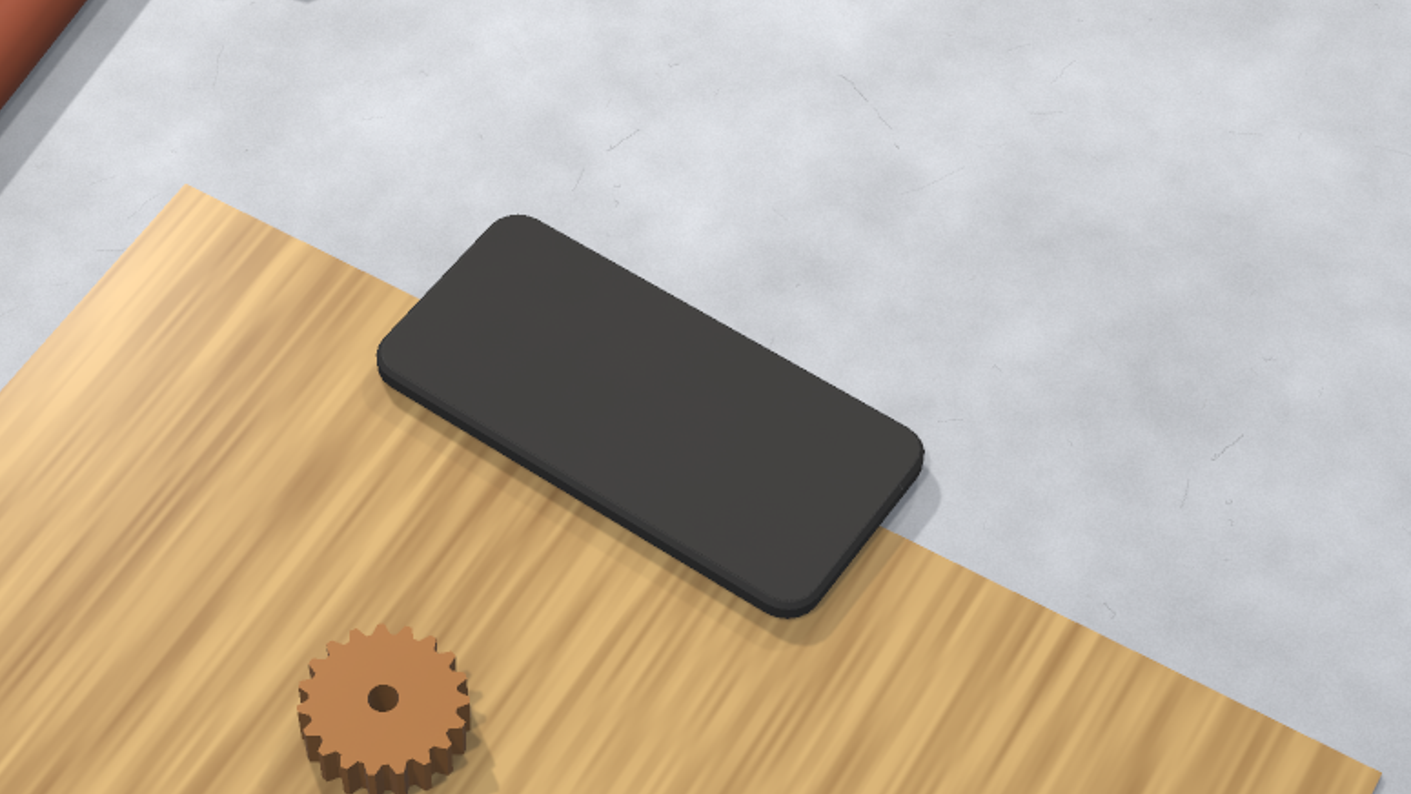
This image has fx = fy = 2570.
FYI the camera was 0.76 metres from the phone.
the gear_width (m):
0.05
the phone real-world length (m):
0.16
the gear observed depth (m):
0.7
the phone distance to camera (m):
0.76
